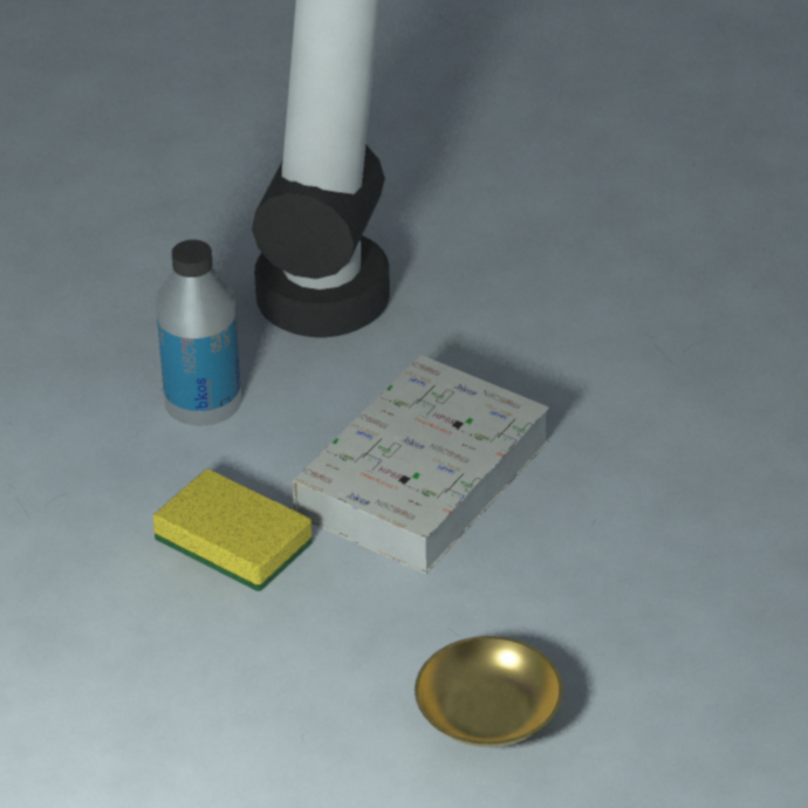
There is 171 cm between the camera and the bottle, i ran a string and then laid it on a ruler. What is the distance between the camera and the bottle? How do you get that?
Distance from the camera = 171.0 cm (your figure)
So the depth is 171.0 cm.
